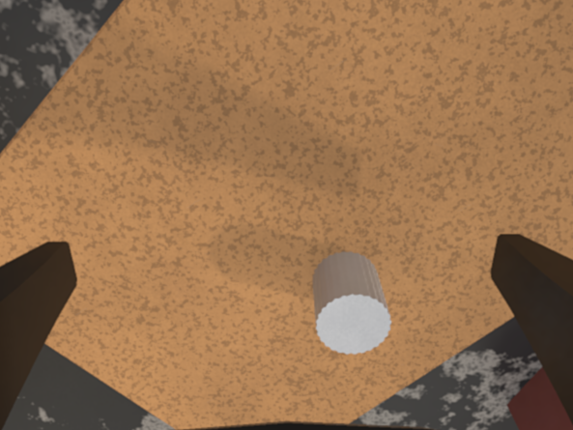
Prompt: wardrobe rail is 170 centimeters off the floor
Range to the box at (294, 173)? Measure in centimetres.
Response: The depth at the box at (294, 173) is 14 centimeters.

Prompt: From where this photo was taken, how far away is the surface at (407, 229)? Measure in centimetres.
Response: The surface at (407, 229) sits 15 centimeters from the camera.

